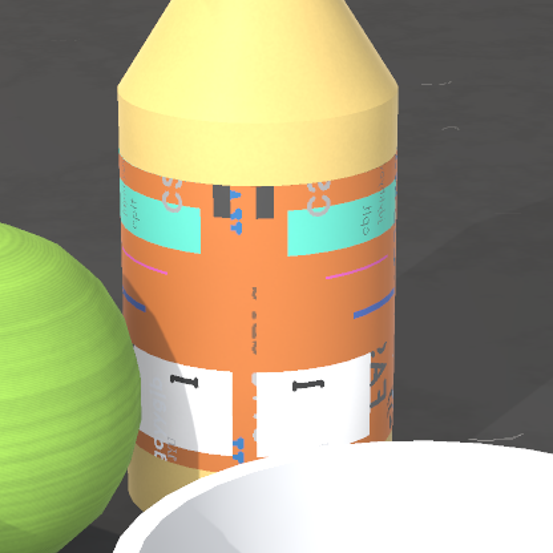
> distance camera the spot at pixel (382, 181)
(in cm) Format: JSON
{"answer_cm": 48.7}
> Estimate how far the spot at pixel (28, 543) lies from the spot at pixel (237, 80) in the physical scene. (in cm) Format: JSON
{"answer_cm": 10}
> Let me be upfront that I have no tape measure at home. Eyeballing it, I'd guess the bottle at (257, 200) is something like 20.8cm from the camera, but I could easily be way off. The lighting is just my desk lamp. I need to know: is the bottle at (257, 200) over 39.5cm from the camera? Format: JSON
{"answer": true}
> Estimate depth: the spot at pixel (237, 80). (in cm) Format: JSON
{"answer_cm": 47}
